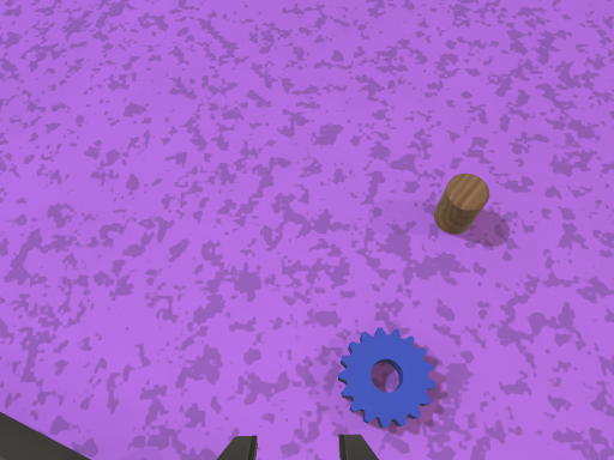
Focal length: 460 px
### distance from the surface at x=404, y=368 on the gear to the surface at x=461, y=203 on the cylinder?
approximately 7.5 centimeters

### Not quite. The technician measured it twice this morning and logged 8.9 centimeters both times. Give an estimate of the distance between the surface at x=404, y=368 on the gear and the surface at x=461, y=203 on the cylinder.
8.9 centimeters

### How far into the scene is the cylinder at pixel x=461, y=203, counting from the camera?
approximately 24 centimeters

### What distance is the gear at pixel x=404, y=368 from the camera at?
approximately 22.7 centimeters

